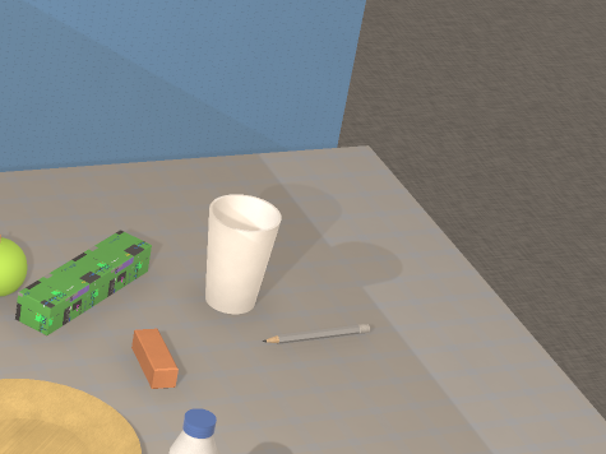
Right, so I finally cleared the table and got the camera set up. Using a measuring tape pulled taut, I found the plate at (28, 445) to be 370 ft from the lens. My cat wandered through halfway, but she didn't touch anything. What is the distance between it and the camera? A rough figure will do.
About 8 ft, going by the photo. Is 370 ft a typo?
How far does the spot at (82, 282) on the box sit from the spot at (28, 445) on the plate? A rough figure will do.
My estimate is 1 ft.
